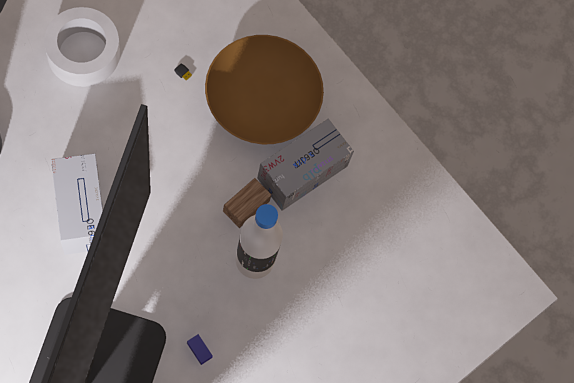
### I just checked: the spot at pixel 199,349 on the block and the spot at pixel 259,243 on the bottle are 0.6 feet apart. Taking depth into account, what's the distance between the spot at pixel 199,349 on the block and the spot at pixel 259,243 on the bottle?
0.6 feet

